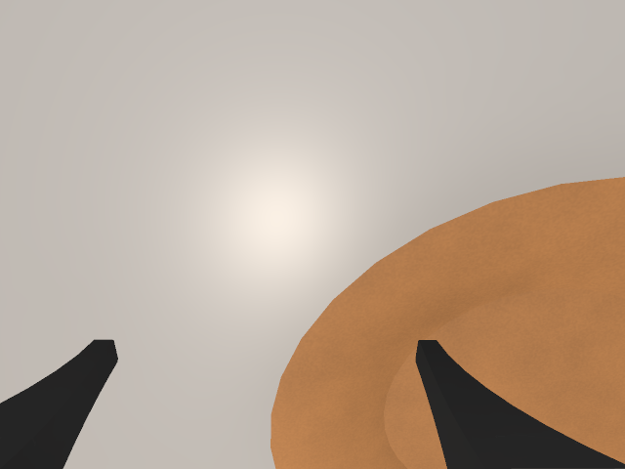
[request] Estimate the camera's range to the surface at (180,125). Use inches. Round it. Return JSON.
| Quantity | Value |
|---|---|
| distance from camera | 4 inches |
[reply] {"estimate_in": 4}
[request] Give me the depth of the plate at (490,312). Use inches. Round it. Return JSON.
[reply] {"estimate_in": 5}
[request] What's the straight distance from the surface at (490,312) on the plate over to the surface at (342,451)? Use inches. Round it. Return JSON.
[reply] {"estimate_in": 3}
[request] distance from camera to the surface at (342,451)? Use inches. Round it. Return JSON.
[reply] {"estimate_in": 5}
